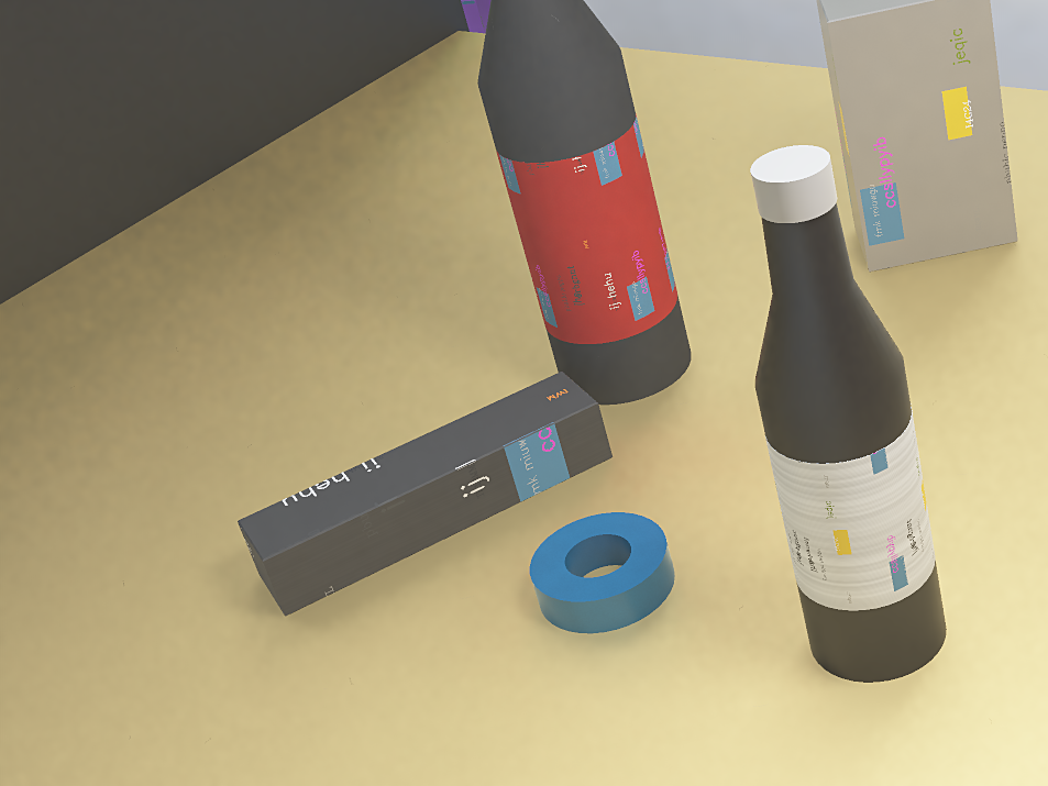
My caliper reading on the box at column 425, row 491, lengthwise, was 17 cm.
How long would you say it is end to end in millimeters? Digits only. 170
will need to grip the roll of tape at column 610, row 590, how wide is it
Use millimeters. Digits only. 58
